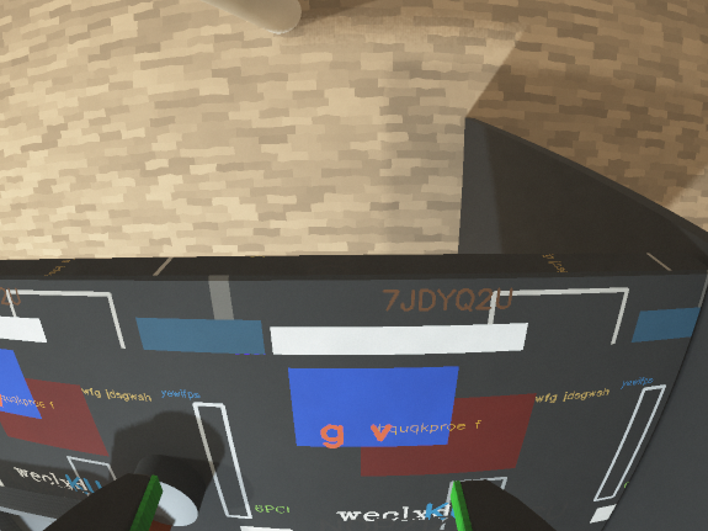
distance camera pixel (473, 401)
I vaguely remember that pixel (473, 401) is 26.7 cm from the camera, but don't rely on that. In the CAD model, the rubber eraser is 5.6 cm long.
25.7 cm

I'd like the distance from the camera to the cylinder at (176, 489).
26.1 cm

